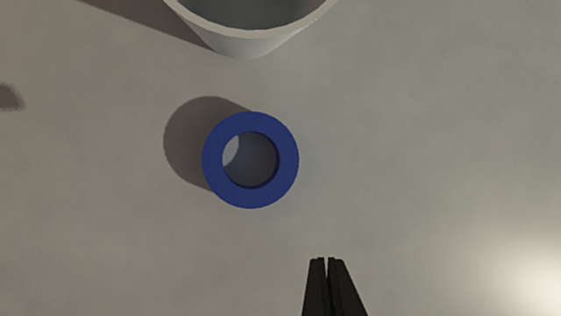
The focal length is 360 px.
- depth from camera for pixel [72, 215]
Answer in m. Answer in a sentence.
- Seen from the camera, pixel [72, 215] lies at a depth of 0.206 m.
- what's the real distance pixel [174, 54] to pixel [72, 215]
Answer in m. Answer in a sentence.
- The vector from pixel [174, 54] to pixel [72, 215] has a length of 0.108 m.
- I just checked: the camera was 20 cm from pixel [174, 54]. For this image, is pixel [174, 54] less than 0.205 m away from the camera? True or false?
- true
